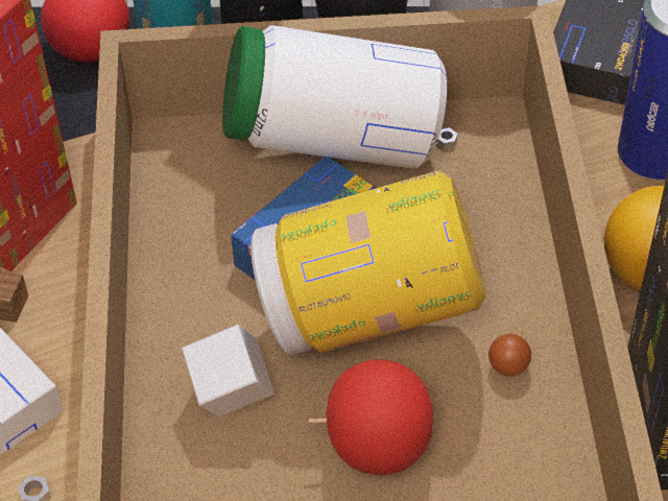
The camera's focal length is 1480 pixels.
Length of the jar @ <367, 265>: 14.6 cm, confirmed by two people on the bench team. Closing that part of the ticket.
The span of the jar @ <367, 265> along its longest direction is 14.6 cm.
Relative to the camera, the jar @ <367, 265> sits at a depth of 95.2 cm.
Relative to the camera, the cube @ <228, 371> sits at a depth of 98.1 cm.
